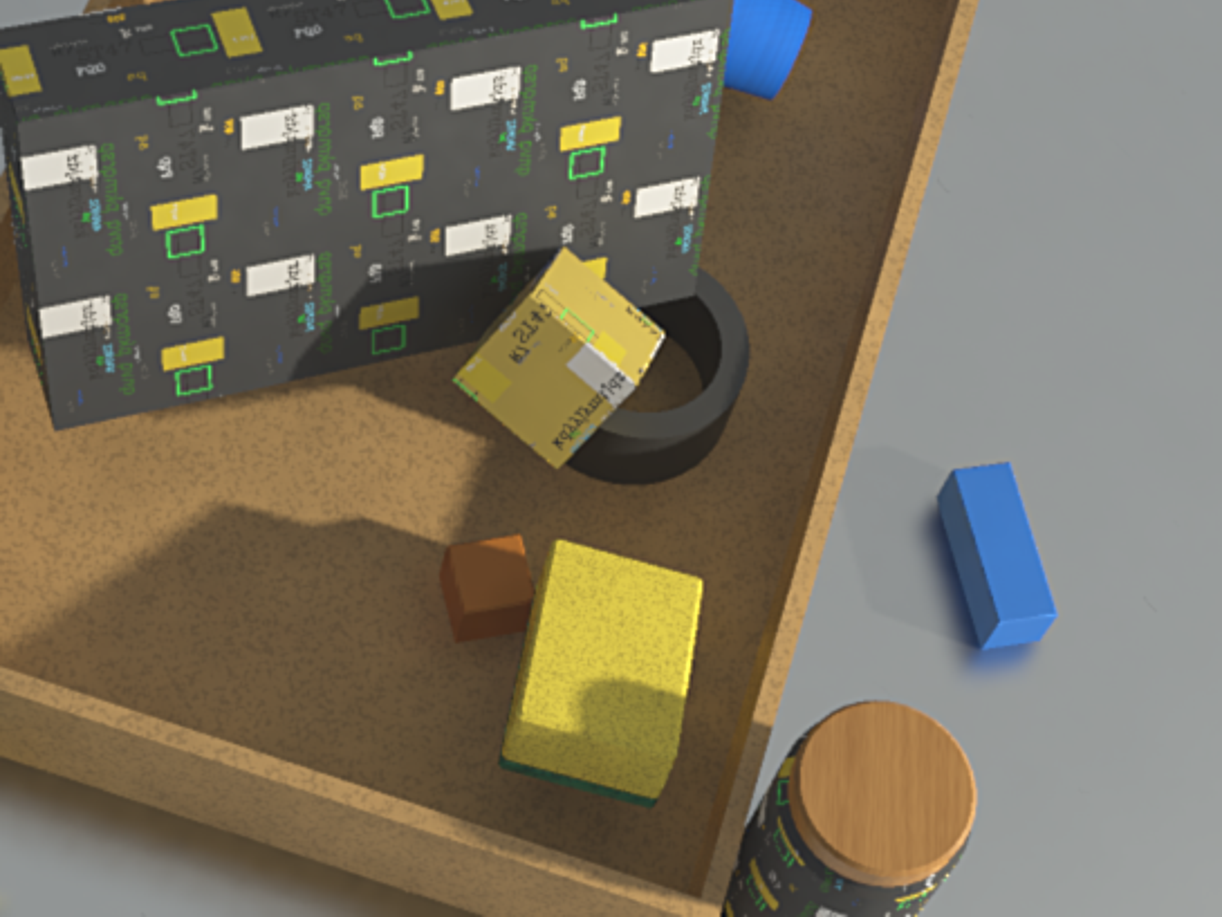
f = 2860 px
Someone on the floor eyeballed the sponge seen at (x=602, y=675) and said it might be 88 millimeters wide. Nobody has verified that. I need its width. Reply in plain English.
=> The sponge seen at (x=602, y=675) measures 71 millimeters across.
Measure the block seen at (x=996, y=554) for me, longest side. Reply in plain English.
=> The longest visible dimension of the block seen at (x=996, y=554) is 86 millimeters.
